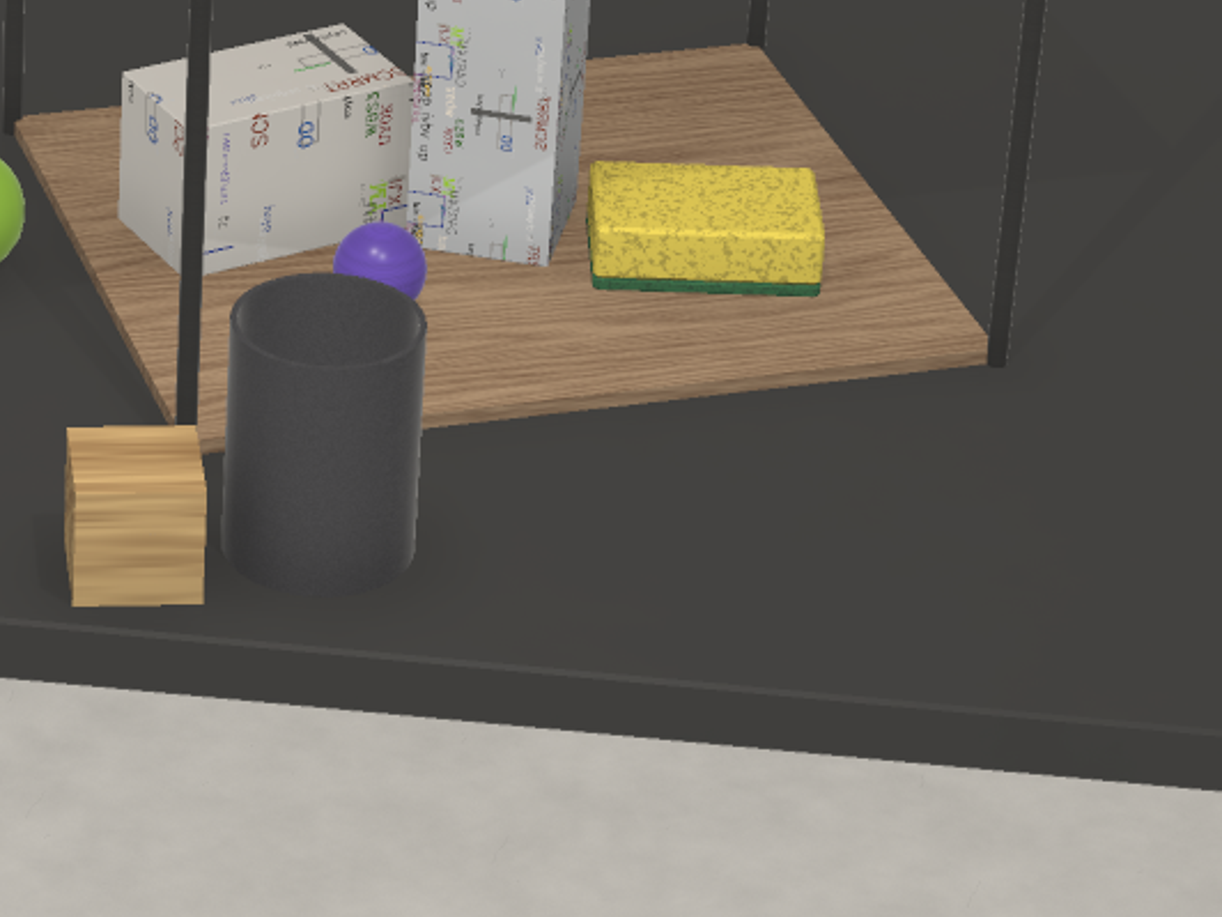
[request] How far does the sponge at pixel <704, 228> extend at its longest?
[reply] 0.11 meters.
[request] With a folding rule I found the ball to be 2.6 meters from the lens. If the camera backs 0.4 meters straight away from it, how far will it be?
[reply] 3 meters.
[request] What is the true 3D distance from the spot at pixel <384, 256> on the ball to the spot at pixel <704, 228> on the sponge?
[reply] 0.15 meters.
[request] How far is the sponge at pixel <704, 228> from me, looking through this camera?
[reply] 2.64 meters.
